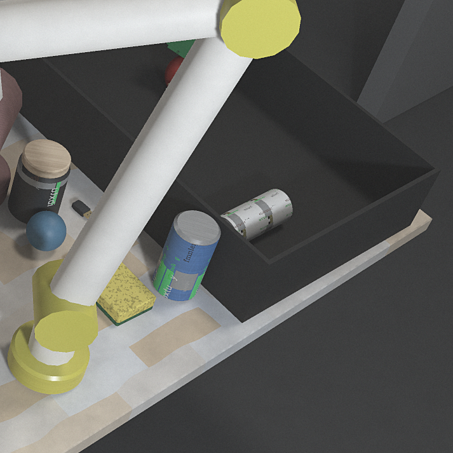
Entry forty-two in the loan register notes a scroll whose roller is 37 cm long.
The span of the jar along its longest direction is 11 cm.
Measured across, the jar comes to 7 cm.
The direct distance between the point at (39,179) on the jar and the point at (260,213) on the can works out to 34 cm.
